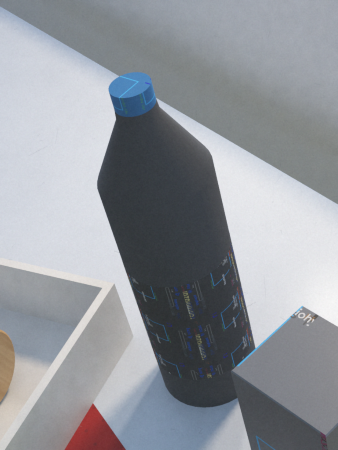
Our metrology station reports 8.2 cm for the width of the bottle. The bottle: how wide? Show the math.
Actual size ≈ 8.2 cm (your figure)
There's nothing to calculate: the width is 8.2 cm.
